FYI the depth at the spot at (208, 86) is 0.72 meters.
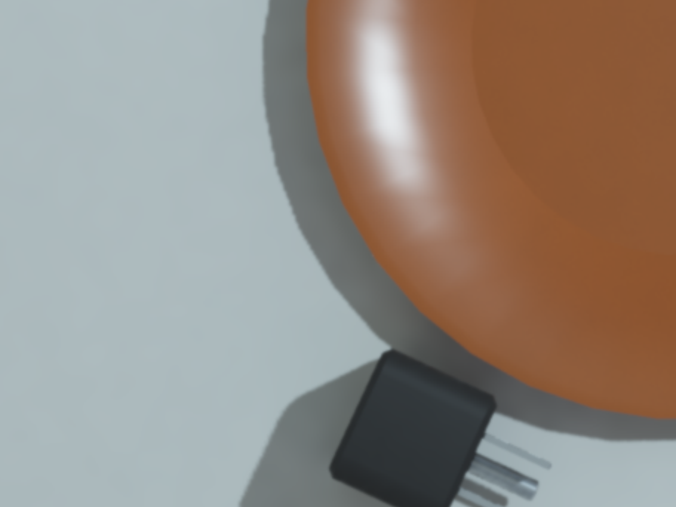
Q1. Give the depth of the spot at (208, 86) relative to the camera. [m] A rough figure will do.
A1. 0.72 meters

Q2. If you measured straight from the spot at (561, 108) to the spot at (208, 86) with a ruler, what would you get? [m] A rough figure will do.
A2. 0.09 meters

